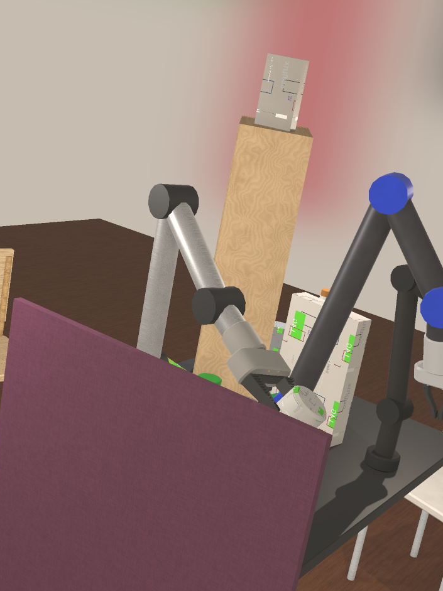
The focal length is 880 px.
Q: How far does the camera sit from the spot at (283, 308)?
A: Around 6.69 m.
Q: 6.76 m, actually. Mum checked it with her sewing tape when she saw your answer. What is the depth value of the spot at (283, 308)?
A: 6.76 m.
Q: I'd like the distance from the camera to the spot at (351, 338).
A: Around 2.09 m.
